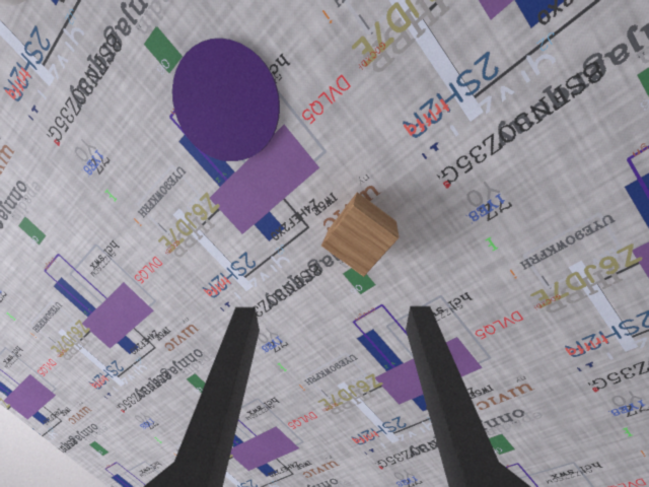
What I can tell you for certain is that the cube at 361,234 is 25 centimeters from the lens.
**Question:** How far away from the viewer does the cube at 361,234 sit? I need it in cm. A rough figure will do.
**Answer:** 25

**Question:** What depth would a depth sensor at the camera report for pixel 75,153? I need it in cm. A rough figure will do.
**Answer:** 32

